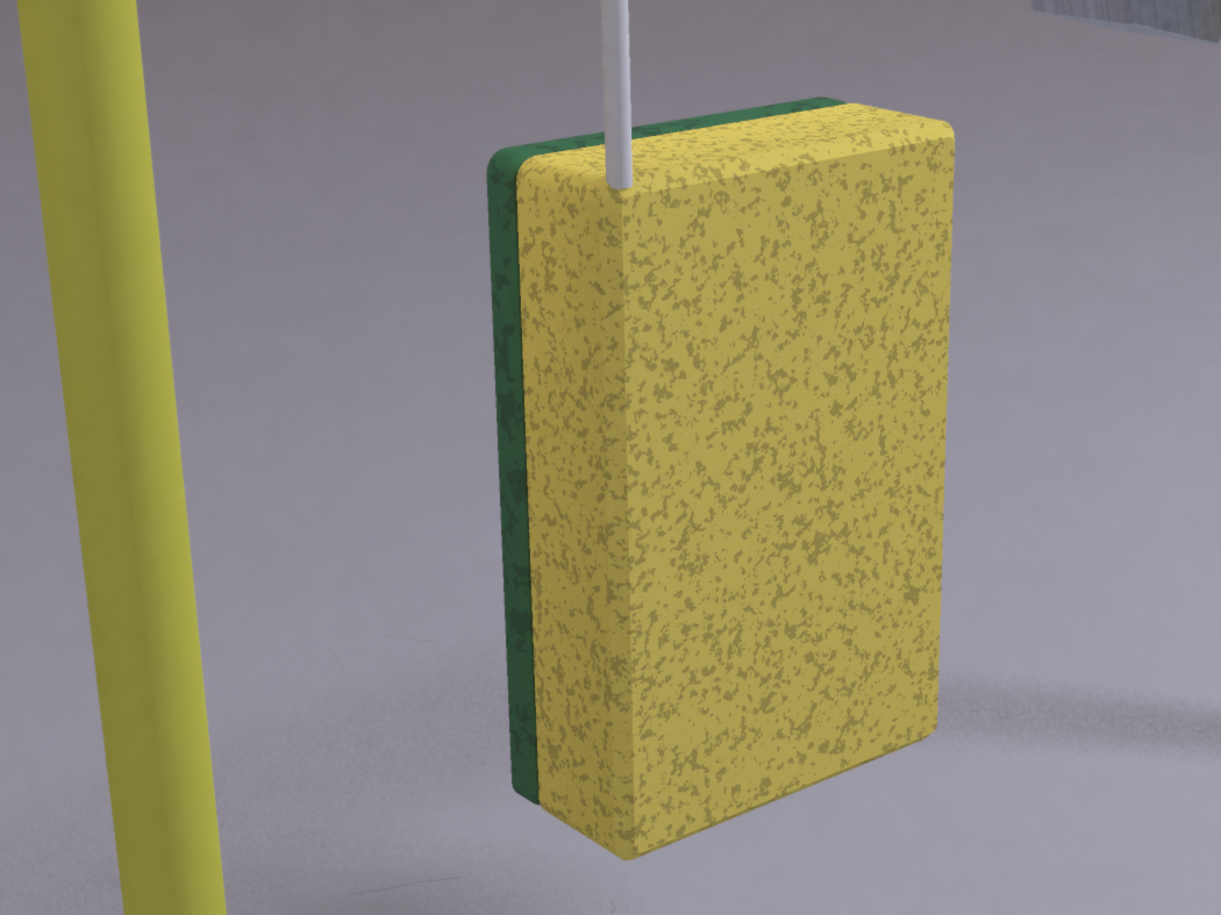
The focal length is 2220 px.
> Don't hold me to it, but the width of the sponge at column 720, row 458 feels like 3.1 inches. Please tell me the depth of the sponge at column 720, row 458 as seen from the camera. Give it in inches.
11.9 inches
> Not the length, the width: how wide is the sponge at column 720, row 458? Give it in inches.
2.6 inches
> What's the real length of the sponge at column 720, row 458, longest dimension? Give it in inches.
4 inches
